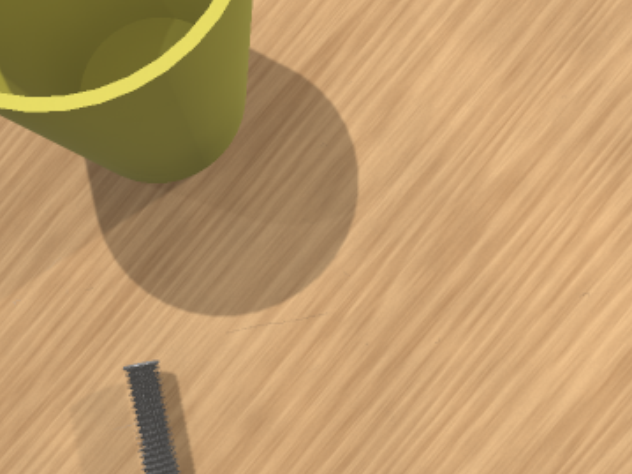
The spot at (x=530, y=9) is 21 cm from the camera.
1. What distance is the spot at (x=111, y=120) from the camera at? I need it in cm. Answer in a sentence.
The distance between the lens and the spot at (x=111, y=120) is 12.9 cm.
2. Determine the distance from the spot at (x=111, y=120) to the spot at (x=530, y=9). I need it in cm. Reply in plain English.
Straight-line distance, the spot at (x=111, y=120) to the spot at (x=530, y=9): 12.5 cm.
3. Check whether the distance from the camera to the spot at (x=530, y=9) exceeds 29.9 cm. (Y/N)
N
